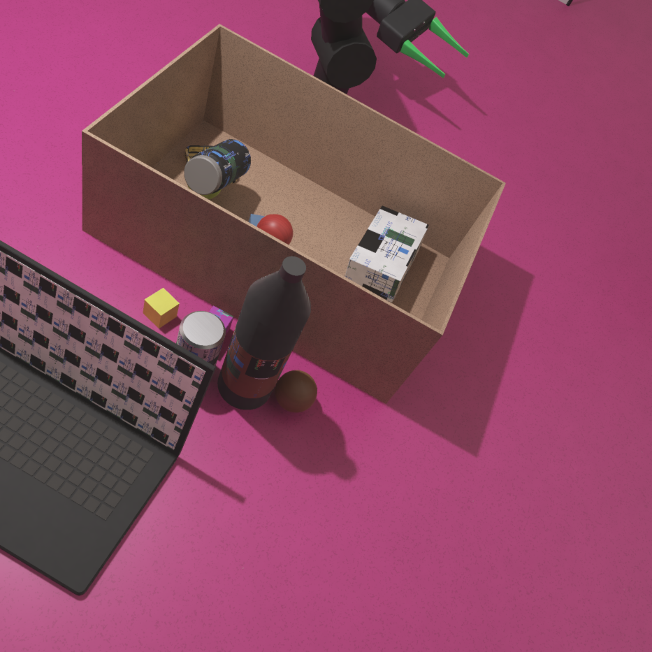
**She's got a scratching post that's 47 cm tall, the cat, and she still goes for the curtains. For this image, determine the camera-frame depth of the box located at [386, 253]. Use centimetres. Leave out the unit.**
119

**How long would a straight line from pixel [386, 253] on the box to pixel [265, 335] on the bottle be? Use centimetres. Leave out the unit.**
42.5

